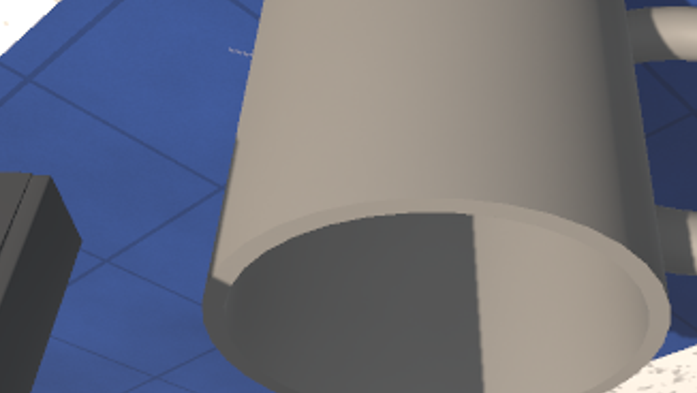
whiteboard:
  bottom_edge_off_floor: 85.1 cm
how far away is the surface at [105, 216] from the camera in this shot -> The surface at [105, 216] sits about 26.2 cm away.
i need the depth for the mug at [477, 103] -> About 12 cm.
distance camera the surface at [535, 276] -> Its depth is about 17.1 cm.
